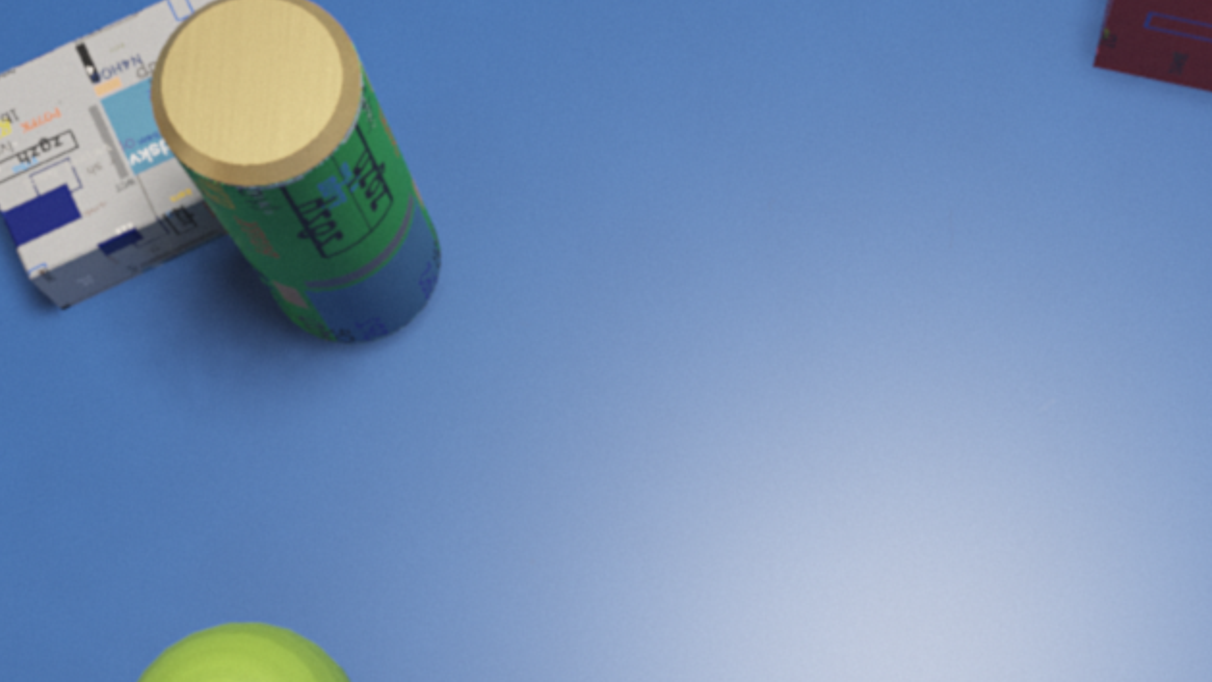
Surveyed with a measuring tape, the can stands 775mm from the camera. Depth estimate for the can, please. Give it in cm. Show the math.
Distance from the camera ≈ 77.5 cm, as given
No estimate is needed, so the answer is 77.5 cm.
